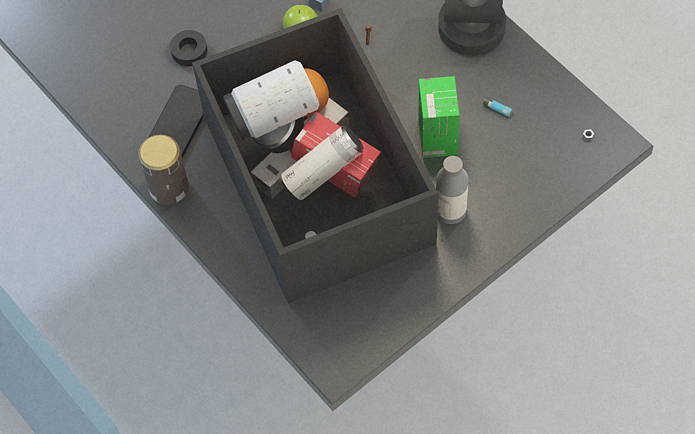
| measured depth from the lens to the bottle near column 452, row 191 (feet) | 8 |
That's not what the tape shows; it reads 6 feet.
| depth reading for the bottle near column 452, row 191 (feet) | 6 |
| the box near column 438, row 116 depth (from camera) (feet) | 6 |
